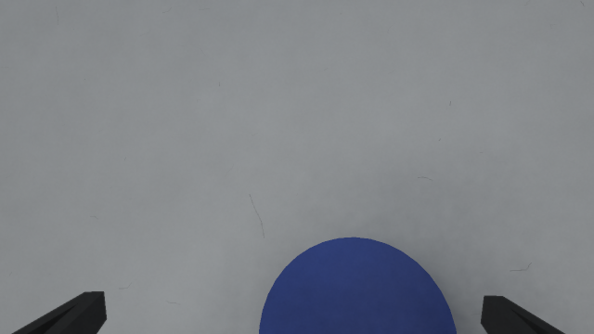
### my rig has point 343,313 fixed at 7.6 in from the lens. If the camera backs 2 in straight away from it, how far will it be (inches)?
That would be 9.6 in.

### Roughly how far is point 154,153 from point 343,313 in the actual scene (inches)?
6.6 in

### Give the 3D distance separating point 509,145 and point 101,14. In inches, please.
13.7 in

